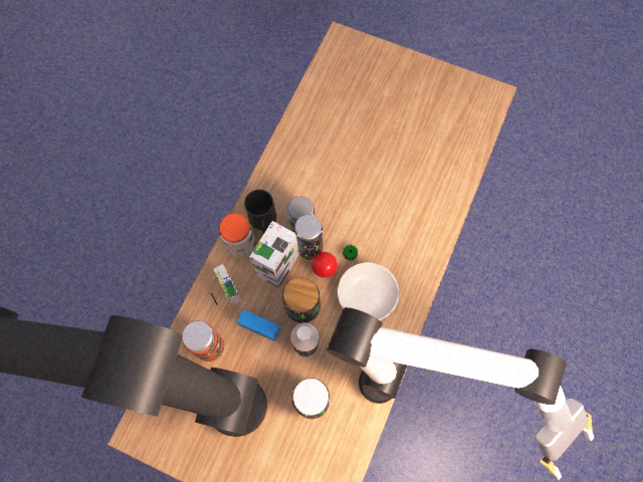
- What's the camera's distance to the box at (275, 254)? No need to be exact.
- Roughly 1.32 m.
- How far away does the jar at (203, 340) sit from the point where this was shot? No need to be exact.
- Roughly 1.27 m.
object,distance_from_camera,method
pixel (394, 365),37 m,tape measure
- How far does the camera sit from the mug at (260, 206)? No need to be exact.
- Roughly 1.53 m.
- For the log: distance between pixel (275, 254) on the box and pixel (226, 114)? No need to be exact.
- Roughly 1.36 m.
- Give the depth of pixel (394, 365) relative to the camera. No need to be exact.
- It looks closer to 1.18 m, so I'd double-check that 37 m.
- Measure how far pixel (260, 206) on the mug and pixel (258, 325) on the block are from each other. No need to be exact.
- Roughly 0.32 m.
